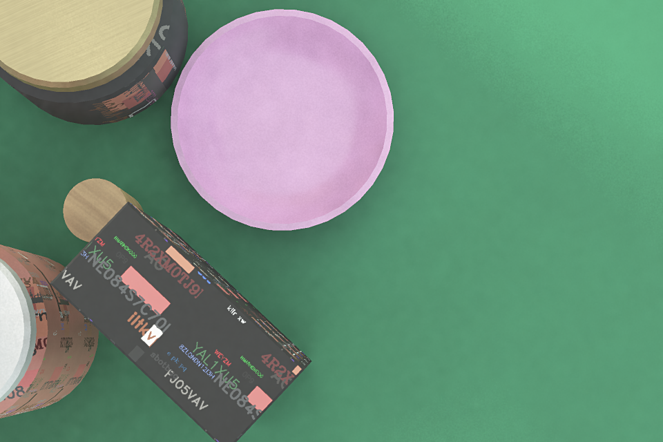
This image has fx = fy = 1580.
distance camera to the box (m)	0.539
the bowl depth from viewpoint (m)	0.723
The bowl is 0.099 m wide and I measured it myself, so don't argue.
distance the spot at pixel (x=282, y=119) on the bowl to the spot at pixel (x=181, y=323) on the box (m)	0.202
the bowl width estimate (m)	0.099
